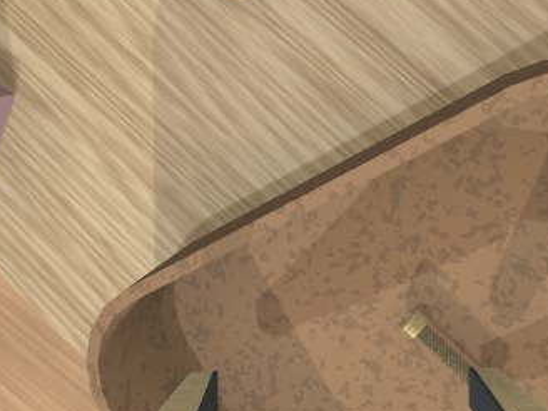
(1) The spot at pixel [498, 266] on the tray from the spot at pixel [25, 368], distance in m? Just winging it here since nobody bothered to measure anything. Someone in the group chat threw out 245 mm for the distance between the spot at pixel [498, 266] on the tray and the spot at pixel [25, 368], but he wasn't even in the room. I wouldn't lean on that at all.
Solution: From the spot at pixel [498, 266] on the tray to the spot at pixel [25, 368] it is 0.187 m.
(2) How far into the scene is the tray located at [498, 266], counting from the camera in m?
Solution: In camera coordinates, the tray located at [498, 266] has a depth of 0.157 m.
